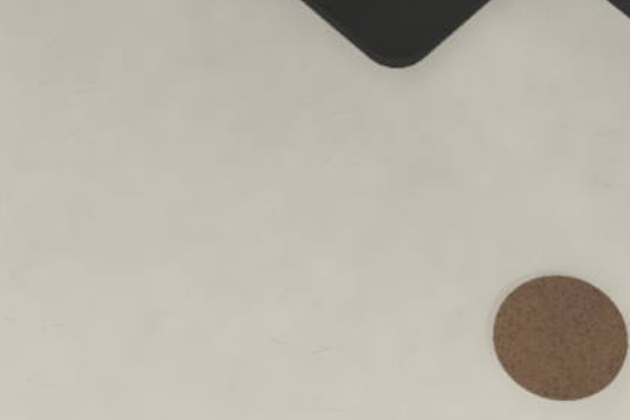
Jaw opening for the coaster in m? 0.09
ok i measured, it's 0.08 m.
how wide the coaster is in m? 0.08
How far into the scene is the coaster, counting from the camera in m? 1.17
